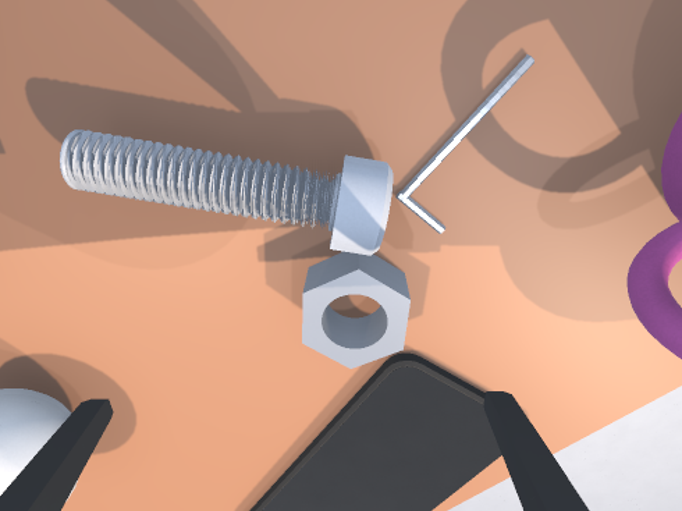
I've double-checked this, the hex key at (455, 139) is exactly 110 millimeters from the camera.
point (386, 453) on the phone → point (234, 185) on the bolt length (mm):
118
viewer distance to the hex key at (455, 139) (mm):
110
